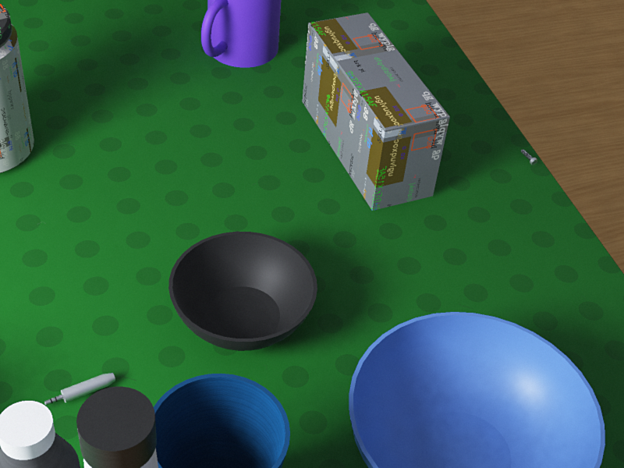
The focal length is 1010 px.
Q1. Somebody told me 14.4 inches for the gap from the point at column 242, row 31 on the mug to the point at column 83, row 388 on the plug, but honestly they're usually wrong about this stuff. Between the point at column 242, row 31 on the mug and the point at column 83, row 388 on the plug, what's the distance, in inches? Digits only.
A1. 17.3

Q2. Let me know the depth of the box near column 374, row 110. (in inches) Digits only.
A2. 34.4

